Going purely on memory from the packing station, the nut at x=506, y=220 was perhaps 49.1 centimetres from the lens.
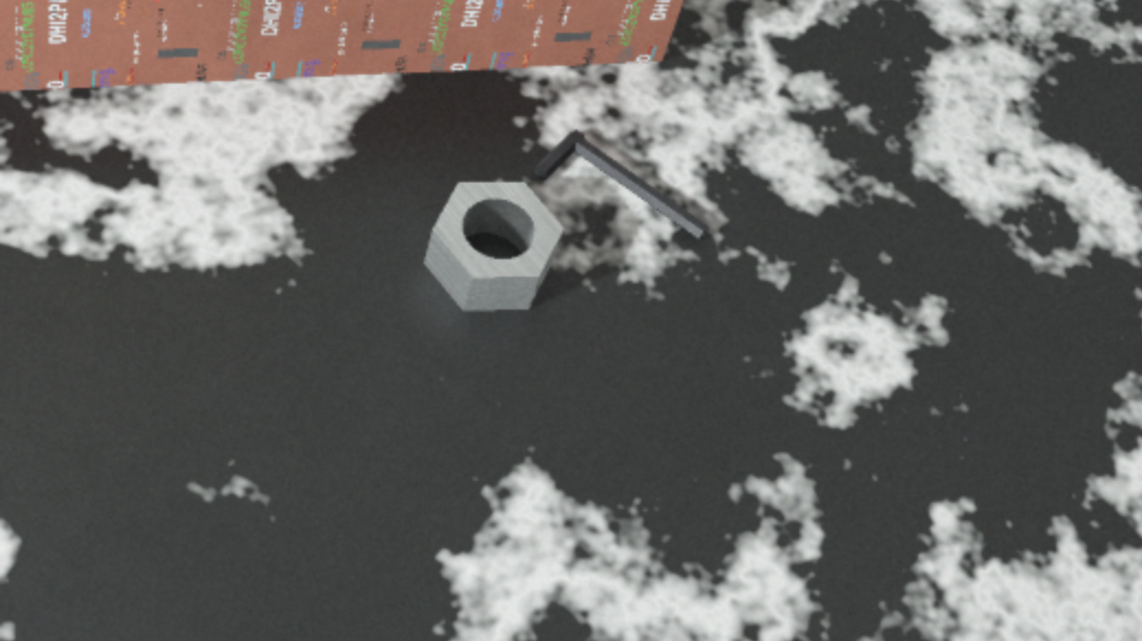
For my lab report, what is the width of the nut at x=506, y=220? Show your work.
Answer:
Depth ≈ 63.6 cm
Endpoints: (440, 220), (546, 273)
Span in pixels = sqrt((546 - 440)^2 + (273 - 220)^2) = 119 px
Focal length ≈ 2310 px
True span = depth * span in pixels / focal length = 63.6 * 119 / 2310 = 3.3 cm
